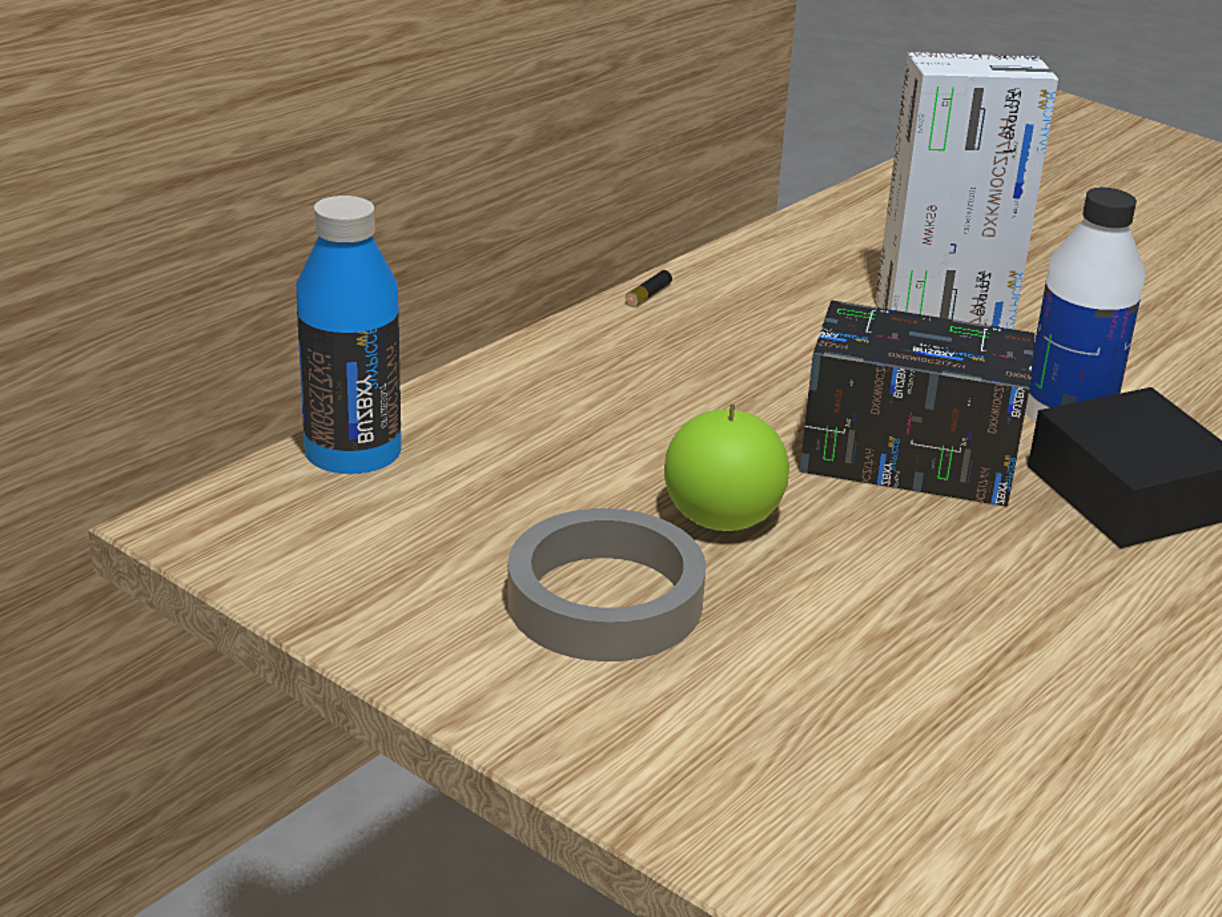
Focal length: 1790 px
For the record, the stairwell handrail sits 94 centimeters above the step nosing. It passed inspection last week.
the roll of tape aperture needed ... 10 centimeters
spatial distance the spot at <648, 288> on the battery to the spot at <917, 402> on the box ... 27 centimeters
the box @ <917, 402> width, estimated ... 12 centimeters
